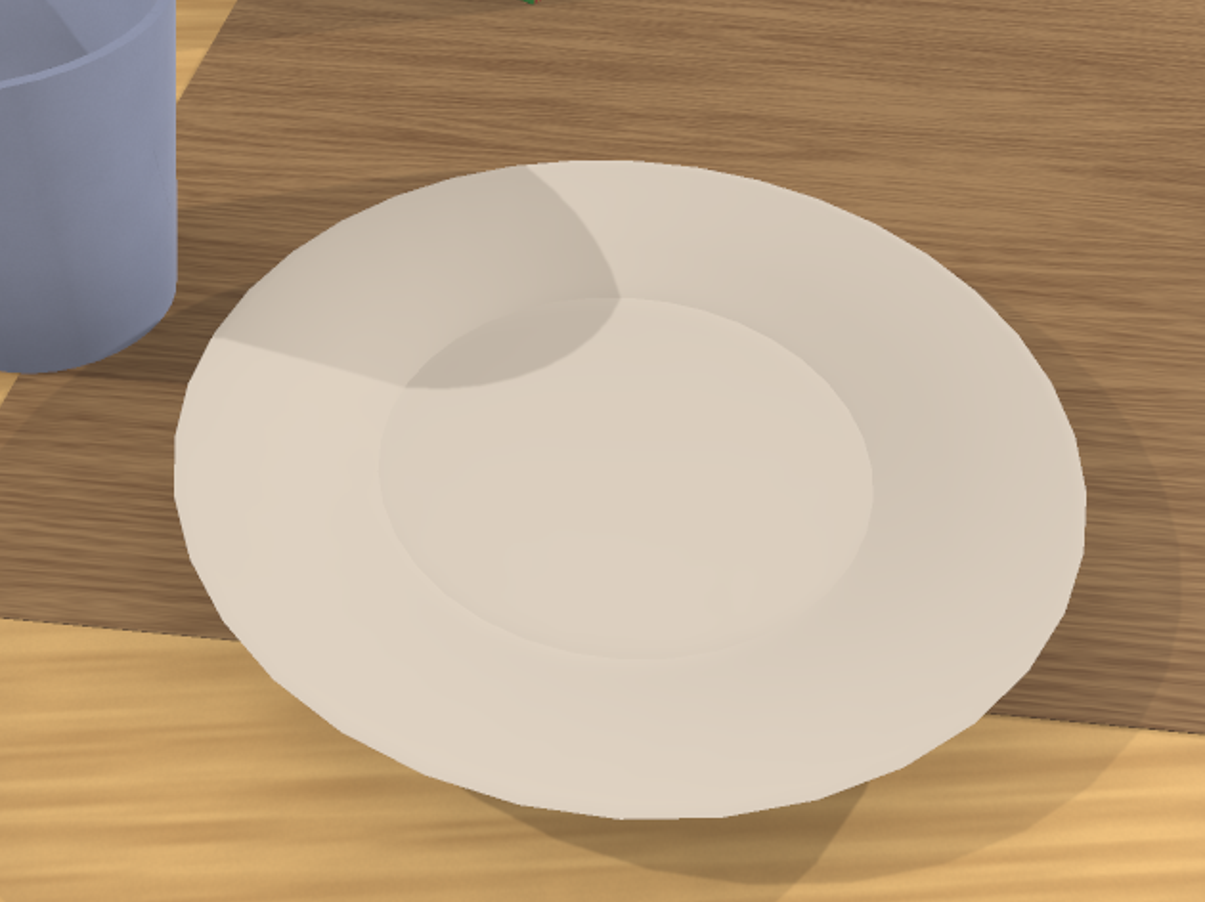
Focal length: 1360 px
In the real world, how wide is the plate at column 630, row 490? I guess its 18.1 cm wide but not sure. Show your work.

Depth ≈ 29.8 cm
Edges: (175, 490), (1085, 490)
Size in pixels = 1085 - 175 = 910 px
Real size = depth * size in pixels / focal length = 29.8 * 910 / 1360 = 19.9 cm
